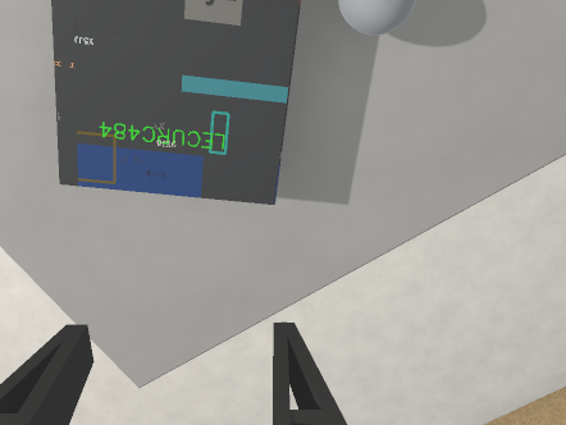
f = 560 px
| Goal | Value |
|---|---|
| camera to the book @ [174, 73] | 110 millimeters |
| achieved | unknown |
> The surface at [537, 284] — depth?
about 1410 millimeters
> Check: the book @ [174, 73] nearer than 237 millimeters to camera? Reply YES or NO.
NO
